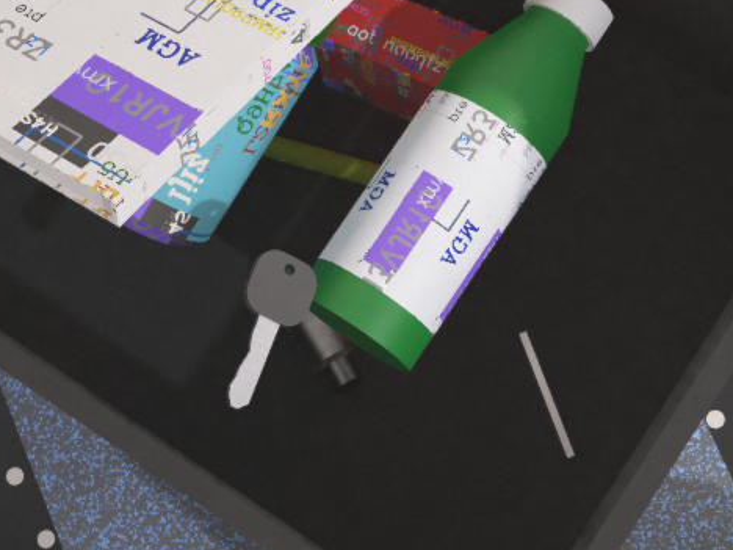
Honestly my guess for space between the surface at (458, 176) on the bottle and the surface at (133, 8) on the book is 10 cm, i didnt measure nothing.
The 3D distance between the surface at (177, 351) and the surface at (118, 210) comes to 19.5 cm.
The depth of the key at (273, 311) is 63.7 cm.
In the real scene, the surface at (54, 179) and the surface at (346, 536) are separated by 22.4 cm, point to point.
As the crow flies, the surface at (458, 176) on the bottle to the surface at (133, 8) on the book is 12.4 cm.
